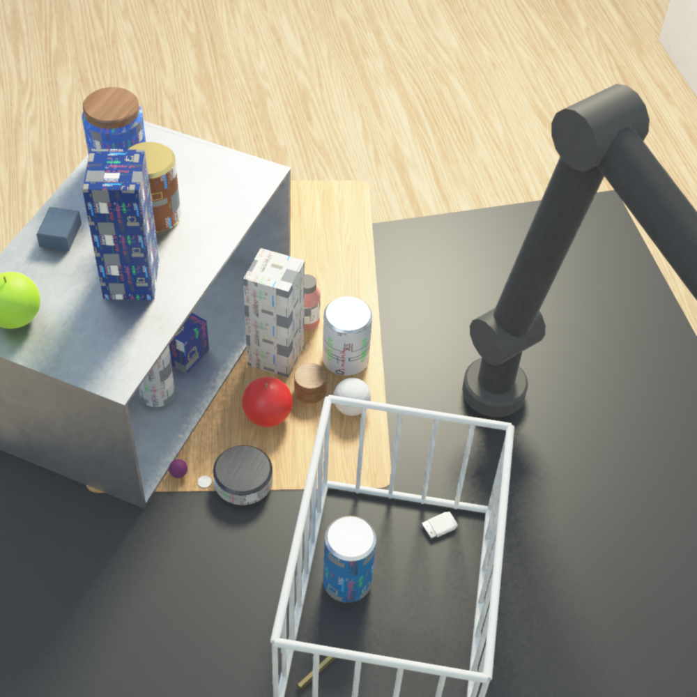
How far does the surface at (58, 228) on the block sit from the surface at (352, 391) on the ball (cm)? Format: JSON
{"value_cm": 48}
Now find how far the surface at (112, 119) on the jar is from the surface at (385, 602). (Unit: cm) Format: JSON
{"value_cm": 77}
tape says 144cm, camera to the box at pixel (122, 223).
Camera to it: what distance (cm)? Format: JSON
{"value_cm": 144}
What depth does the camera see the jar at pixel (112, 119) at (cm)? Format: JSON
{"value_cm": 161}
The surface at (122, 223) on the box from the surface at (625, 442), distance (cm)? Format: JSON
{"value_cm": 82}
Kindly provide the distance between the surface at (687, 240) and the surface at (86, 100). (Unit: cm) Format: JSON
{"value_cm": 87}
